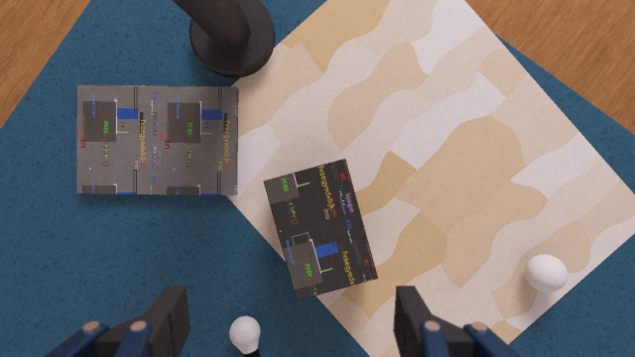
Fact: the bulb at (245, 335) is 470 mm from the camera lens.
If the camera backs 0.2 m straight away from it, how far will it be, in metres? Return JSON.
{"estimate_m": 0.67}

